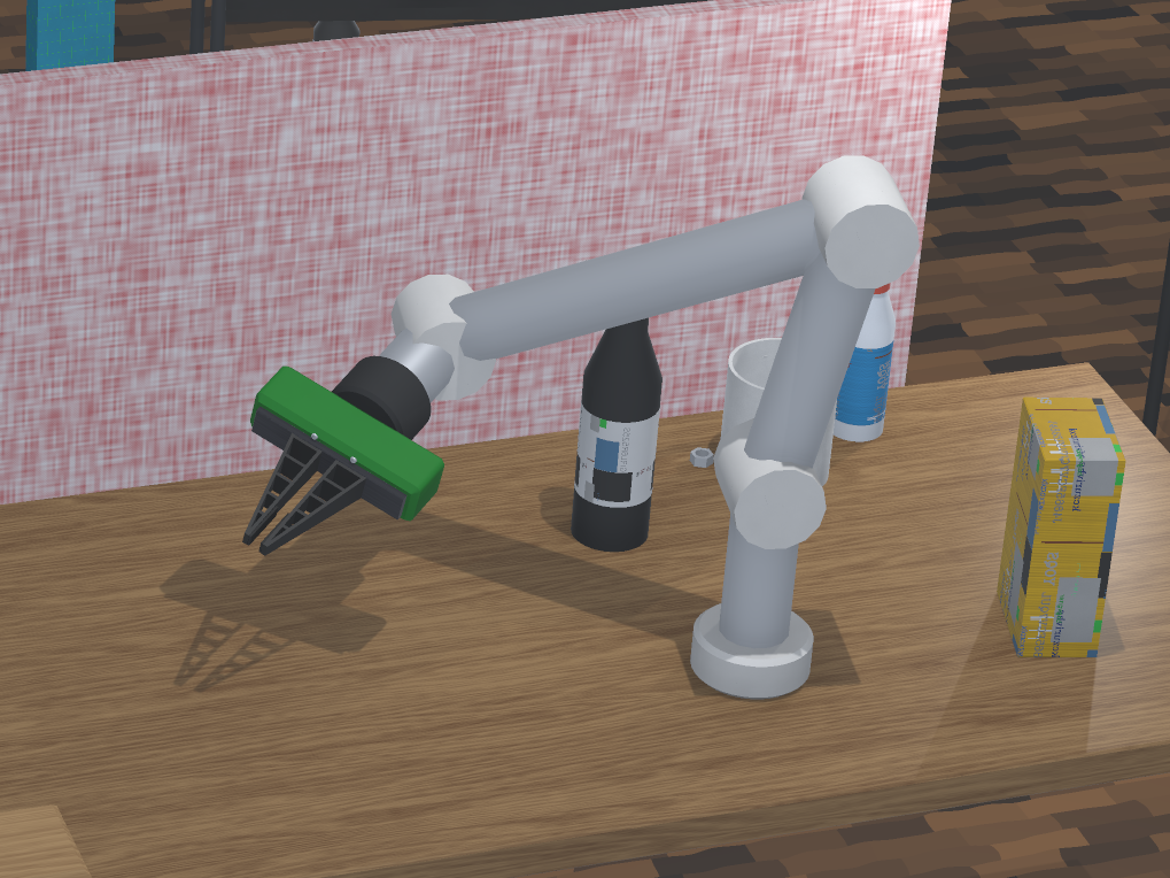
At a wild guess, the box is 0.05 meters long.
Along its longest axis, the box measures 0.19 meters.
